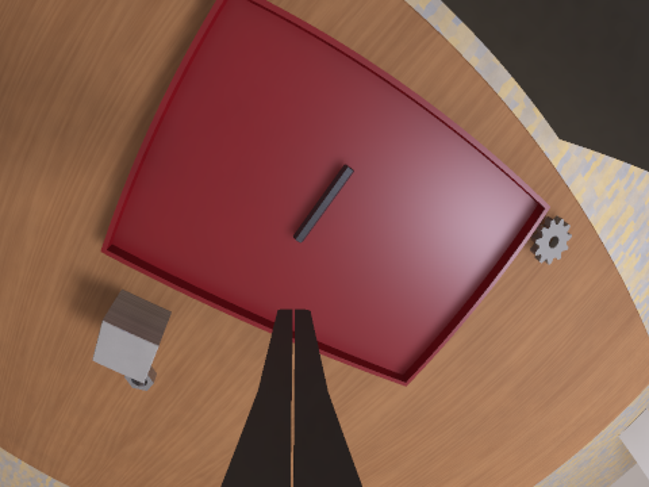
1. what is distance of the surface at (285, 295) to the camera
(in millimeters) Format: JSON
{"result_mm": 299}
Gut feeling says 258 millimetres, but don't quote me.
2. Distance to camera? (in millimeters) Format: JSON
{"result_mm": 299}
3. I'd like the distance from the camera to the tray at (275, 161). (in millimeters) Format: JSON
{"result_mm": 254}
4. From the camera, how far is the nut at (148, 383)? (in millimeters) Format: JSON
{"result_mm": 311}
